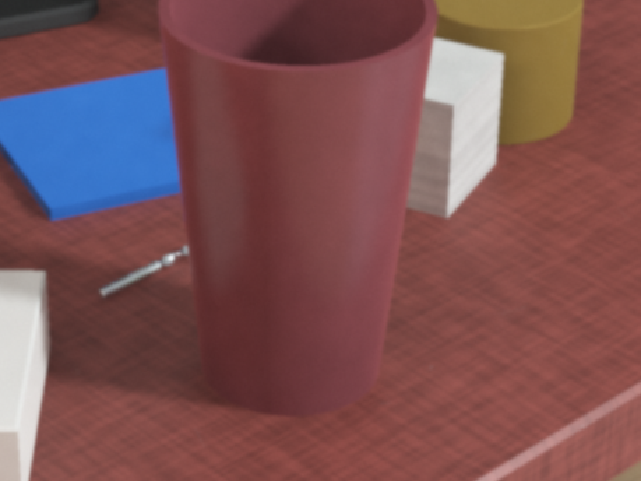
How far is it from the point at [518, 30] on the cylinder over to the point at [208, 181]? Roughly 185 millimetres.
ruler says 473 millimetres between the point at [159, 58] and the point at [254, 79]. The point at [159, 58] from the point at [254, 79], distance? 473 millimetres.
